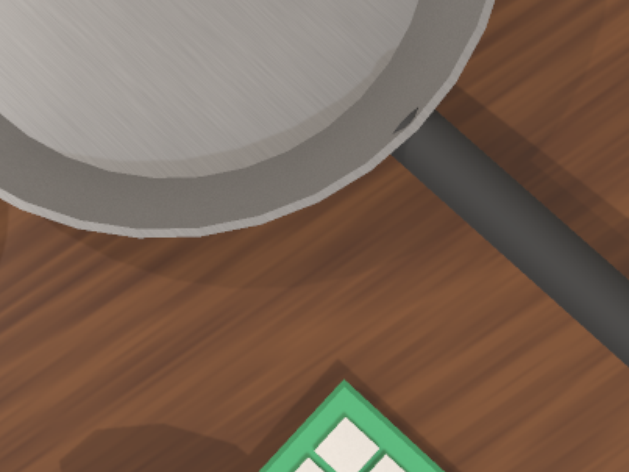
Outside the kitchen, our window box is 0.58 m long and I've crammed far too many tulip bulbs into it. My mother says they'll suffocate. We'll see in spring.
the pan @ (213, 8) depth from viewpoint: 0.92 m.
